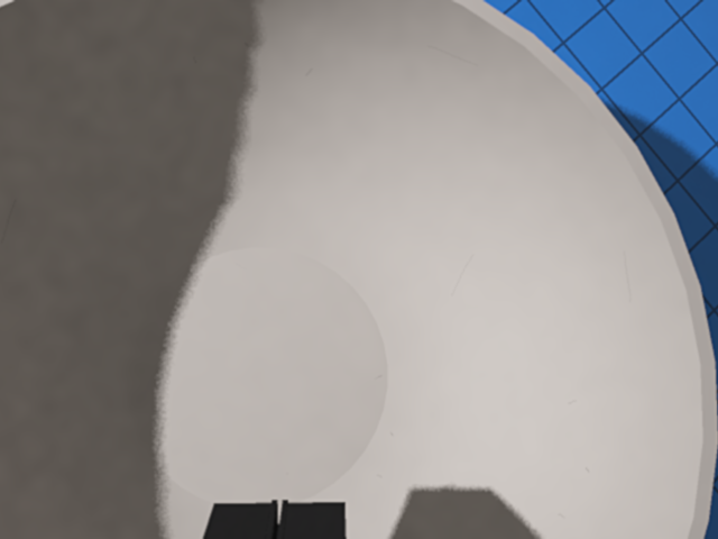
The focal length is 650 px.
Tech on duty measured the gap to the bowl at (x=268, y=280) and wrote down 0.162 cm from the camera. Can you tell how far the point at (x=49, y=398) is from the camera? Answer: 0.146 m
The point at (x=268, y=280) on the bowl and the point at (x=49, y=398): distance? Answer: 0.057 m
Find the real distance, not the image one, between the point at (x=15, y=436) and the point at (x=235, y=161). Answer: 0.079 m
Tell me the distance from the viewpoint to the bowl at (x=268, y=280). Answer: Roughly 0.162 m. The 0.162 cm figure must have the wrong number or unit.
